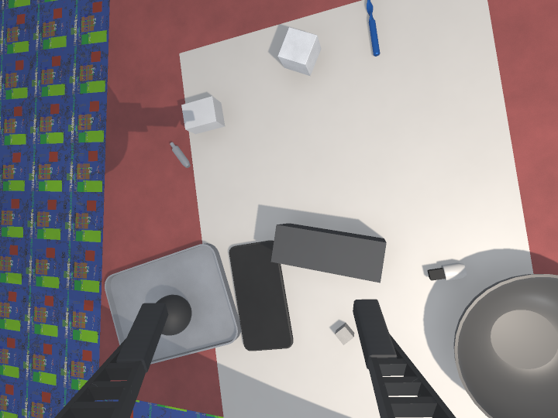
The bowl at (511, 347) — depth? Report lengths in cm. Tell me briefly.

Around 40.6 centimetres.

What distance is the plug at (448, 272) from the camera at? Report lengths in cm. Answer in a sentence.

It's about 41.2 centimetres away.

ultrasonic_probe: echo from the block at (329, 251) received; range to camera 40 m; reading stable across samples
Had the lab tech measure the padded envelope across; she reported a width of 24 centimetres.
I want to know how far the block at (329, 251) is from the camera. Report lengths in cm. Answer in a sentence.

About 39.9 centimetres, going by the photo. Is 40 m a typo?

